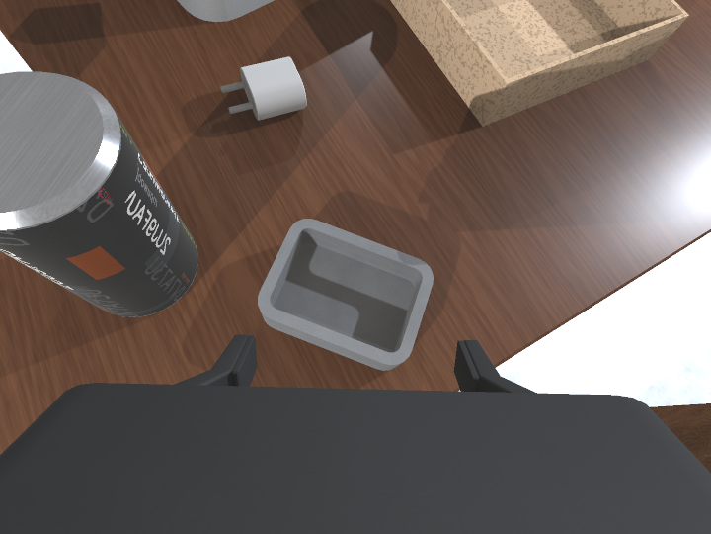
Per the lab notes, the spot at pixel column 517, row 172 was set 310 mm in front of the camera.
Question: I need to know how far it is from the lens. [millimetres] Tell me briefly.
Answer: Depth: 310 mm.

